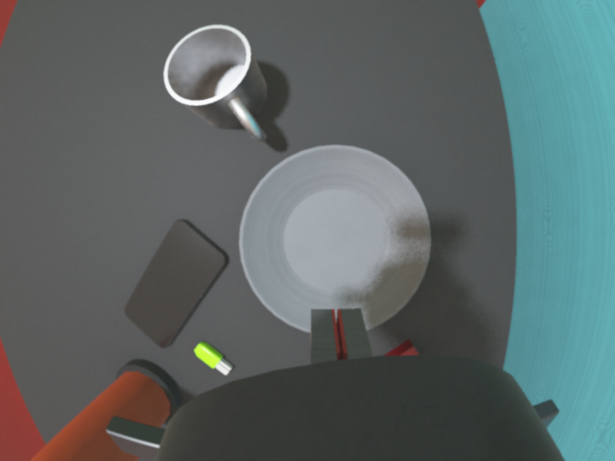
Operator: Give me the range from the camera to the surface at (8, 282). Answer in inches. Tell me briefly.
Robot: Looks like 12 in.
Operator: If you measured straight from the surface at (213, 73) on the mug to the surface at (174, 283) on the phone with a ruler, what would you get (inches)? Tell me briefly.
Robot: 8.7 in
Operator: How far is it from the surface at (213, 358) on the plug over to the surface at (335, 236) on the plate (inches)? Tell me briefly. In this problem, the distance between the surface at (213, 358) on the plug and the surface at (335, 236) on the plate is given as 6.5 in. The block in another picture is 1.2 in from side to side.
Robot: I get 6.5 in.
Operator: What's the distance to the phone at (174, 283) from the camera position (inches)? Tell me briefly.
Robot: It's 10.1 in away.
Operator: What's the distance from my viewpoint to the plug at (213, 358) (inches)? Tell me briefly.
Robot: 10.2 in from the camera.
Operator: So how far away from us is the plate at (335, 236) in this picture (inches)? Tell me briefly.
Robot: 9.9 in from the camera.
